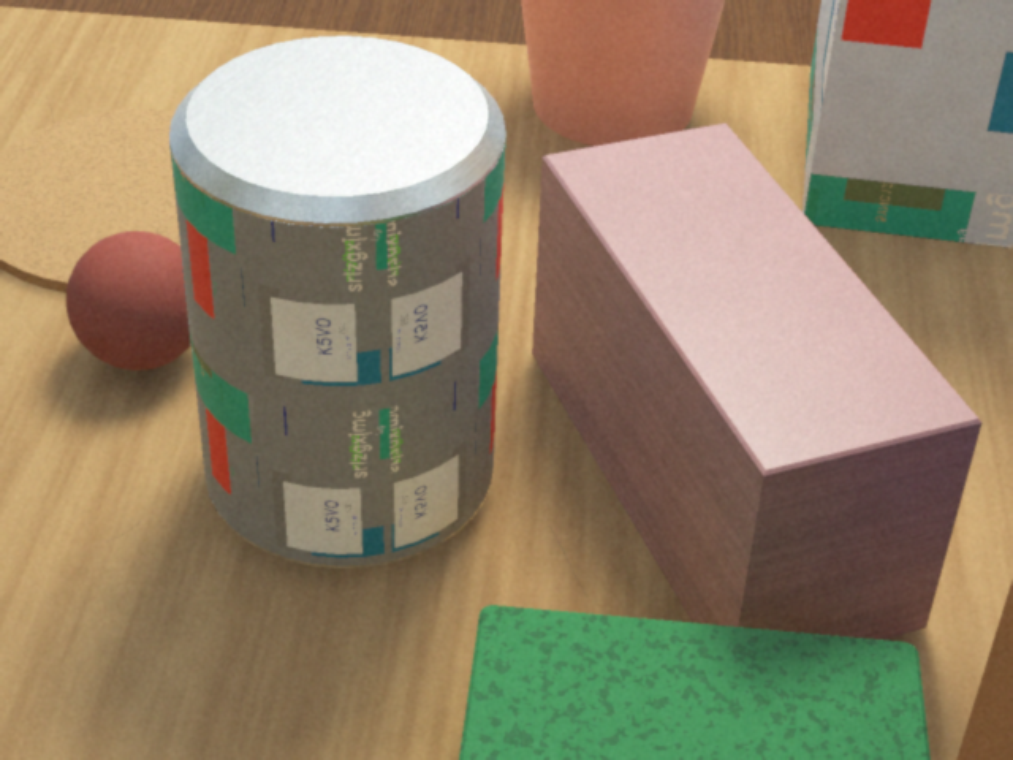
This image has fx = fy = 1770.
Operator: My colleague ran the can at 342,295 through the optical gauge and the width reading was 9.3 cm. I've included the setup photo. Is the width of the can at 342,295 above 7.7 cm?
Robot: yes
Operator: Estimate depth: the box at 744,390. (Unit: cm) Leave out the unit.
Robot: 50.7
